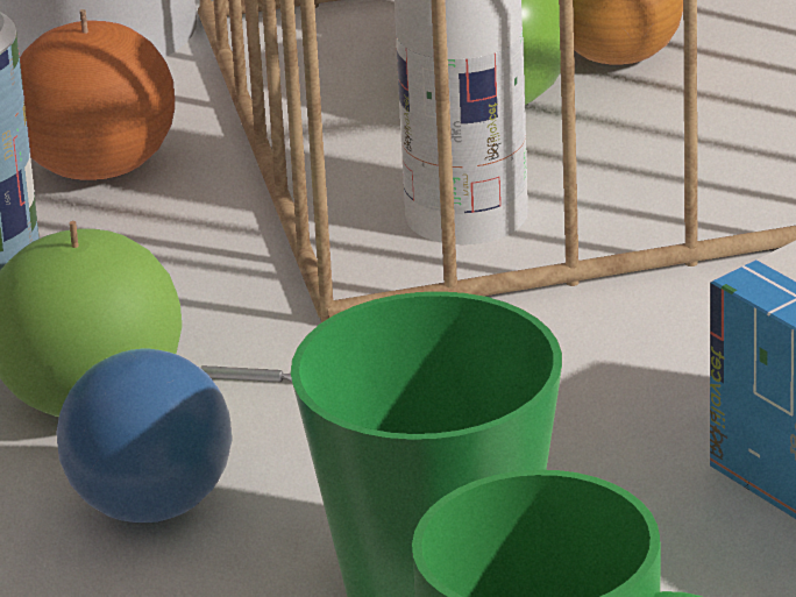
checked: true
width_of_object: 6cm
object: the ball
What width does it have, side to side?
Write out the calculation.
Real span = 6.0 cm (given)
Answer: 6.0 cm
